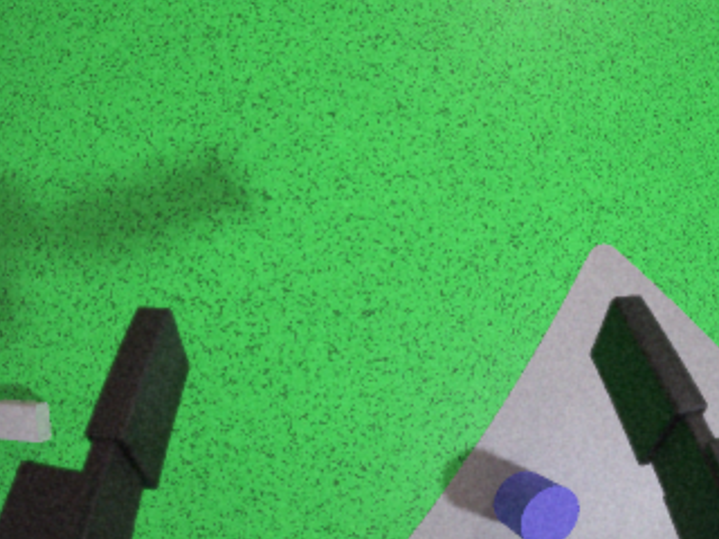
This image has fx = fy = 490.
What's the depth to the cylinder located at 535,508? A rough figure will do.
17 centimeters
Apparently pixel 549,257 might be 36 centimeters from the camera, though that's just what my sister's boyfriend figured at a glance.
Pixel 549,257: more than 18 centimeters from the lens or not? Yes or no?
yes
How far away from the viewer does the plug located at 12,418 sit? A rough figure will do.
16 centimeters
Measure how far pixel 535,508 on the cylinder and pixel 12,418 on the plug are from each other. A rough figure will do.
21 centimeters
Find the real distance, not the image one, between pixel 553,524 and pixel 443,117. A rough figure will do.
18 centimeters
